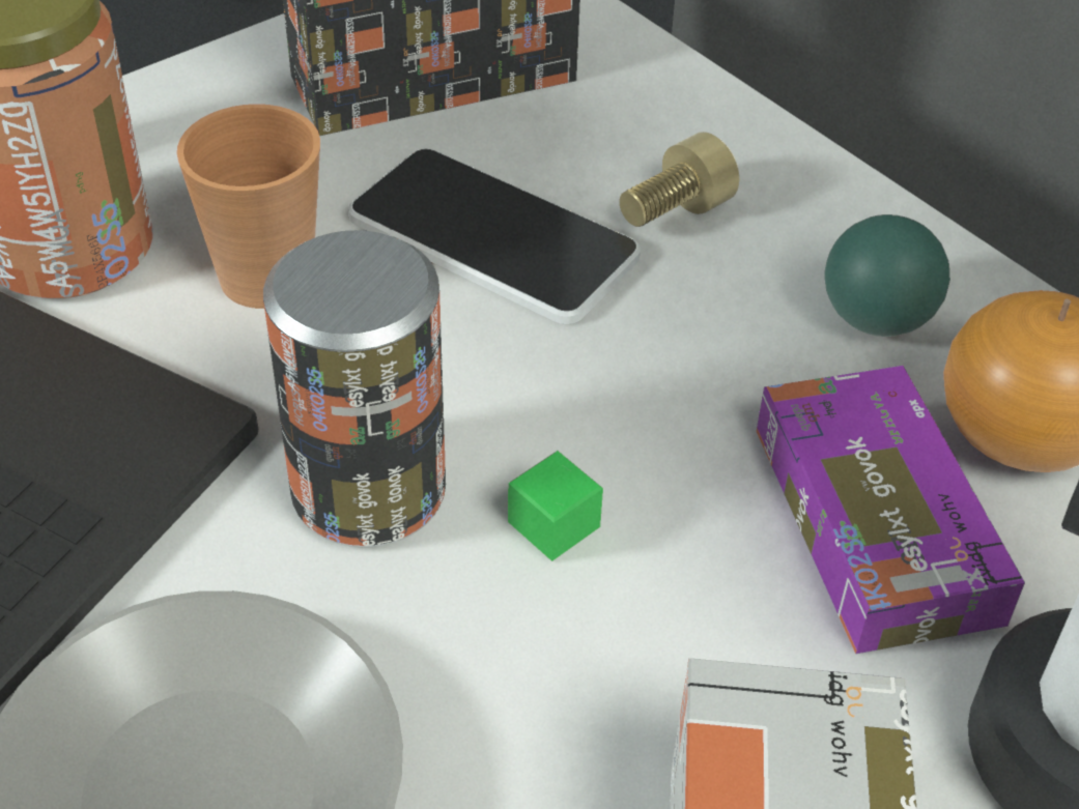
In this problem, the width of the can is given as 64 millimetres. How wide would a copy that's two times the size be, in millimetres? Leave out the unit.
128

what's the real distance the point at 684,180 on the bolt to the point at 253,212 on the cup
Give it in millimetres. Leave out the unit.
222

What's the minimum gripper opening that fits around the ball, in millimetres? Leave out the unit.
56

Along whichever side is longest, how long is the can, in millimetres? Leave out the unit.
133

